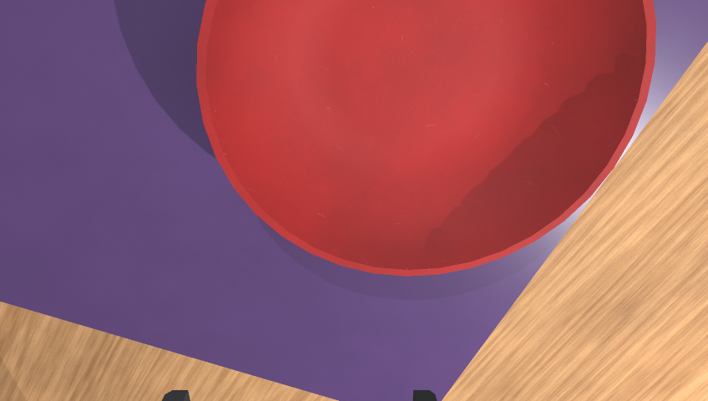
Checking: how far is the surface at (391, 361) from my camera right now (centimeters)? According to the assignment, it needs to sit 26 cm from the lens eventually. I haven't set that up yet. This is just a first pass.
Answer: About 30.5 cm.
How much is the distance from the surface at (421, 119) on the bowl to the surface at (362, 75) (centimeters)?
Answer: About 2.9 cm.
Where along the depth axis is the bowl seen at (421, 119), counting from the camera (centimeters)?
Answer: About 23.6 cm.
